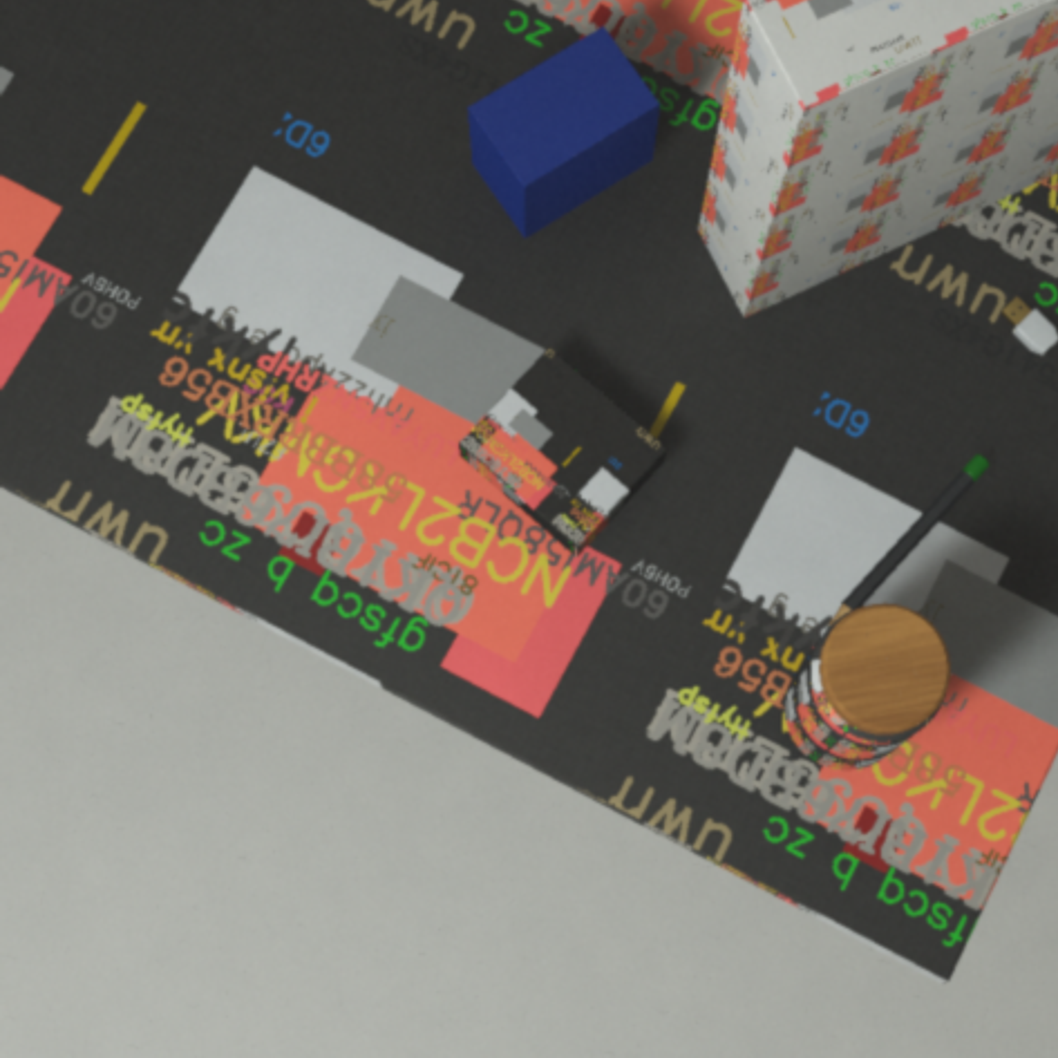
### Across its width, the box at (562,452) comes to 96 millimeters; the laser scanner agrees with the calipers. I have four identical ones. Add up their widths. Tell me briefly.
That comes to 384 millimeters.

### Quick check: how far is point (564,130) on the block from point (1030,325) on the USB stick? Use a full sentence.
A string stretched from point (564,130) on the block to point (1030,325) on the USB stick would measure 312 millimeters.

